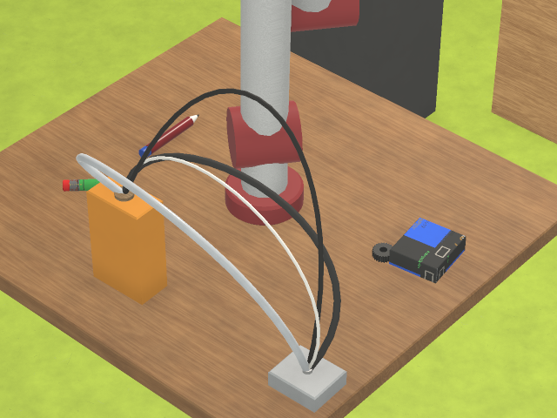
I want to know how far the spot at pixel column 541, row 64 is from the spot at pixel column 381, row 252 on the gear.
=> It's about 1.8 m.
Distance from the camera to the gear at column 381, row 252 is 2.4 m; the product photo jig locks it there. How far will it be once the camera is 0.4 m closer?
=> That would be 2 m.
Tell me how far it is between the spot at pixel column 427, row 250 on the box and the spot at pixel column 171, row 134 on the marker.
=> It comes to 0.5 m.
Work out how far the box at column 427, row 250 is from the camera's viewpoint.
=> The camera is 2.4 m from the box at column 427, row 250.
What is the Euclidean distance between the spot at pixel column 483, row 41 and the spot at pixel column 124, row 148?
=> I get 2.1 m.
